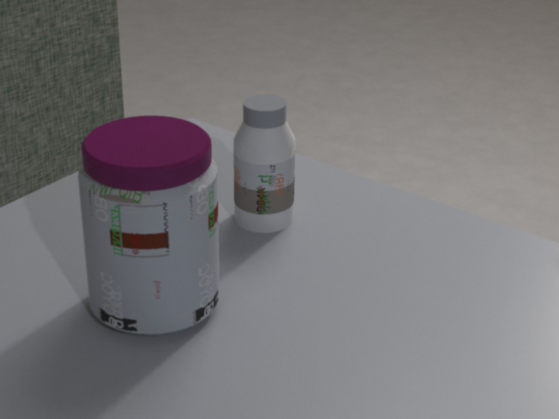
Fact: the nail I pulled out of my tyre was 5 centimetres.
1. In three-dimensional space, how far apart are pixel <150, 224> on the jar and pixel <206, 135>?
6 centimetres
